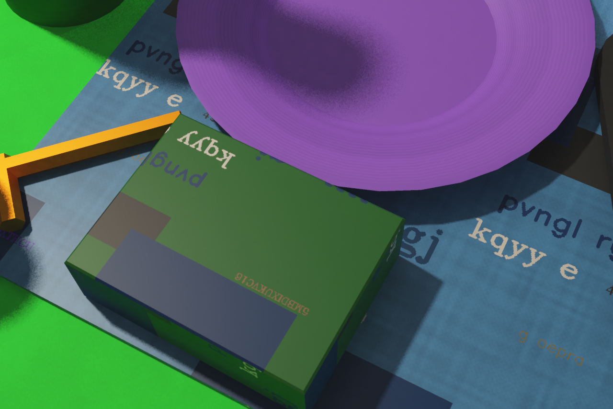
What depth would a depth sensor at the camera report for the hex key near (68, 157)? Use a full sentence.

The camera depth at the hex key near (68, 157) is 31.5 cm.

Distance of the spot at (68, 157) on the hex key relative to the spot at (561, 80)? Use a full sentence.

The Euclidean distance from the spot at (68, 157) on the hex key to the spot at (561, 80) measures 18.9 cm.

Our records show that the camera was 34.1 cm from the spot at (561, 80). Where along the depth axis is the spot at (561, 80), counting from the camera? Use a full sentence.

The z-distance from the camera to the spot at (561, 80) is 34.1 cm.

